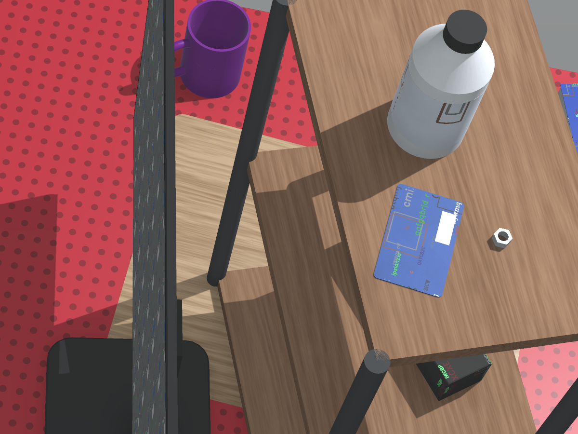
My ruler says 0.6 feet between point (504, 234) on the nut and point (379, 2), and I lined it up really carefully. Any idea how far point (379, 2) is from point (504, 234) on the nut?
0.6 feet
